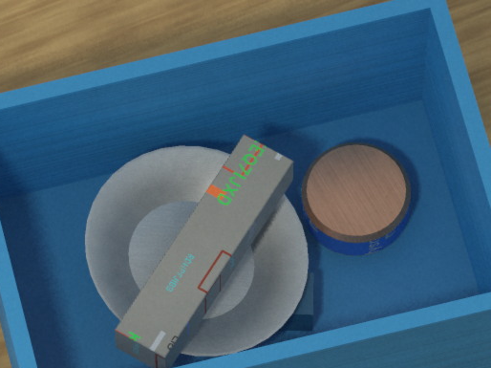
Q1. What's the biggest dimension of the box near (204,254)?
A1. around 0.6 ft

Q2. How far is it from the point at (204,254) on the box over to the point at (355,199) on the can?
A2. around 0.5 ft

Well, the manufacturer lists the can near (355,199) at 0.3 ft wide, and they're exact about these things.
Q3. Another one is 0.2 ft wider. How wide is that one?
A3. 0.5 ft

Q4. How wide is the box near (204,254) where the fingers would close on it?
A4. around 0.2 ft

